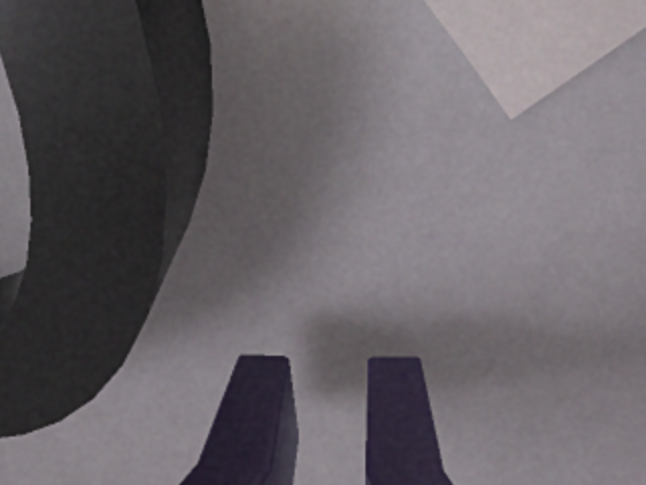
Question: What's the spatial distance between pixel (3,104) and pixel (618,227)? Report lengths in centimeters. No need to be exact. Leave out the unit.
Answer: 10

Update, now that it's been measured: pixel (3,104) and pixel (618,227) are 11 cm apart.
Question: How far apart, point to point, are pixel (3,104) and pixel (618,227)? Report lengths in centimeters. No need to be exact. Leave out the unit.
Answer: 11

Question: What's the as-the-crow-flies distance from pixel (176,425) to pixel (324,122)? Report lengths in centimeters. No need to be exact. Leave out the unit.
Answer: 8

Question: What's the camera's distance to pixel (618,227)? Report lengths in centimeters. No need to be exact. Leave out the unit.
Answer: 10

